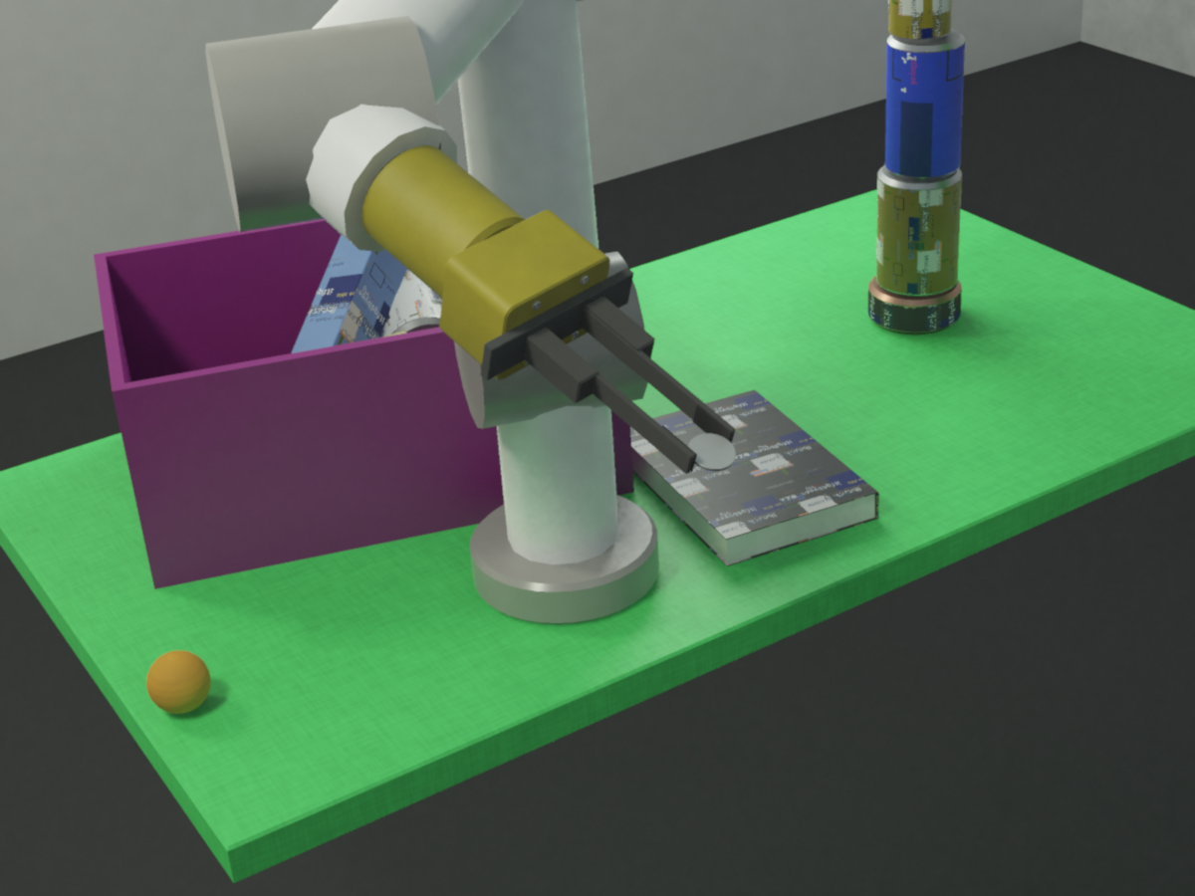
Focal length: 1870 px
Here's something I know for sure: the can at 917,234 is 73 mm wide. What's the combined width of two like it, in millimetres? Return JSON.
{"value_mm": 146}
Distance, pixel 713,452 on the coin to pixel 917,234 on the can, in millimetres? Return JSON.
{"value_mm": 785}
